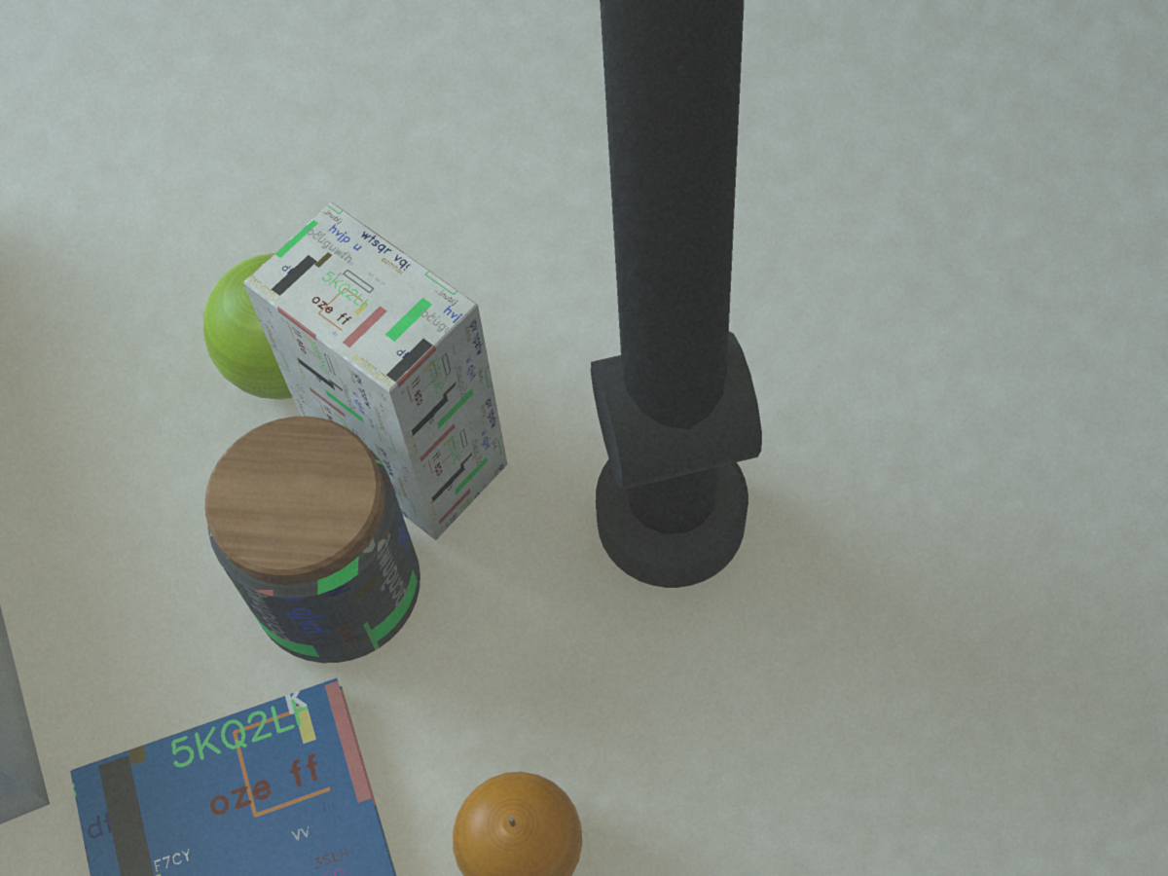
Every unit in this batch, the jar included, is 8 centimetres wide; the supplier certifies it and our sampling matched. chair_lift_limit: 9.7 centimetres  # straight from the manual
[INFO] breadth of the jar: 8 centimetres
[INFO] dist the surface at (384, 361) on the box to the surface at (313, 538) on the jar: 8 centimetres
